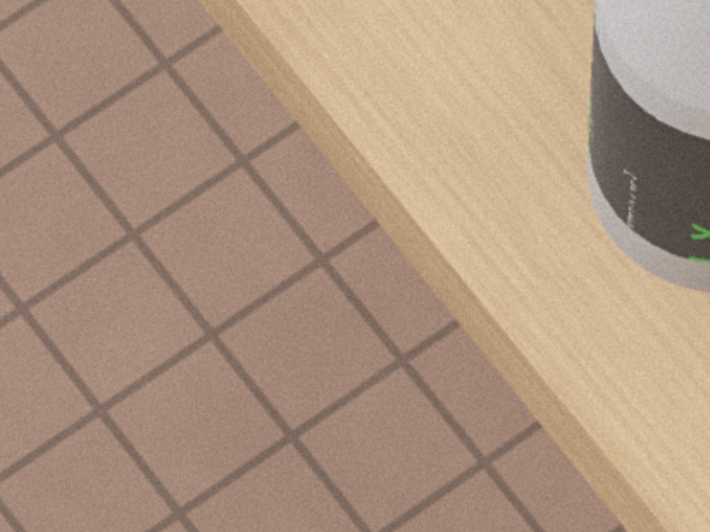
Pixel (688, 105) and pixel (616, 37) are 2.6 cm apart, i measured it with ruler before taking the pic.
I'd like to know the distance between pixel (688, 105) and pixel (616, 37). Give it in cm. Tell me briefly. That's given as 2.6 centimetres.
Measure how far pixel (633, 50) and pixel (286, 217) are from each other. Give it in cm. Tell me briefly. Straight line: 137.5 centimetres.
